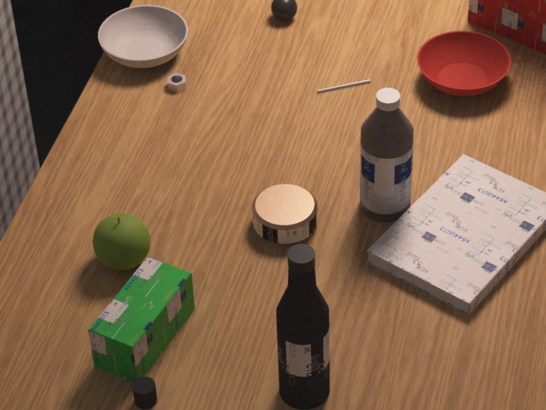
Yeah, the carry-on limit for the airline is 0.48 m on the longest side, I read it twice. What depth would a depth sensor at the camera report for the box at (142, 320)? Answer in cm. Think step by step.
True span ≈ 15.3 cm
Edge pixels: (103, 369), (180, 268)
Span in the image = √((180 − 103)² + (369 − 268)²) = 127 px
Focal length ≈ 1590 px
Depth = focal length × true span ÷ span in the image = 1590 × 15.3 ÷ 127 = 191.6 cm
